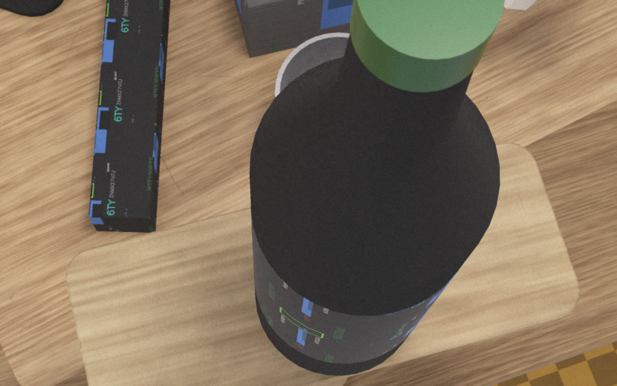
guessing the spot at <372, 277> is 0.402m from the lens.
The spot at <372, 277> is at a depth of 0.31m.
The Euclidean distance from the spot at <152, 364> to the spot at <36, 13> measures 0.389m.
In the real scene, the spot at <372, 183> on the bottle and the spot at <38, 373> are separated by 0.503m, point to point.
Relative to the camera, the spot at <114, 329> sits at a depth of 0.496m.
